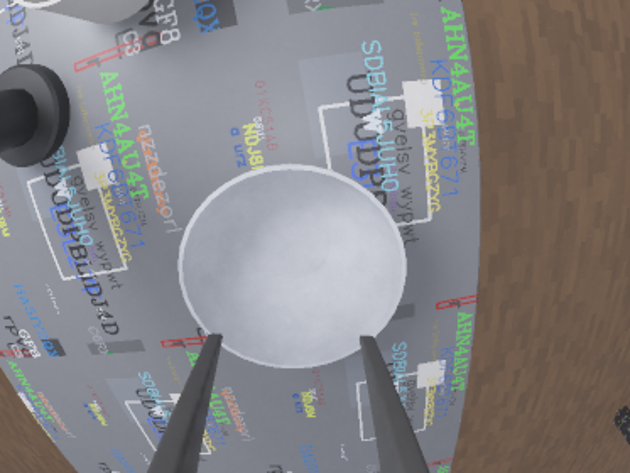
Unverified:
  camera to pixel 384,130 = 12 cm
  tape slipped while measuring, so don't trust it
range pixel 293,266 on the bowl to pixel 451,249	13.9 cm
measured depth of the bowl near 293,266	31.1 cm
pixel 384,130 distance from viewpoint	27.8 cm
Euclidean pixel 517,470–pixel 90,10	276.8 cm
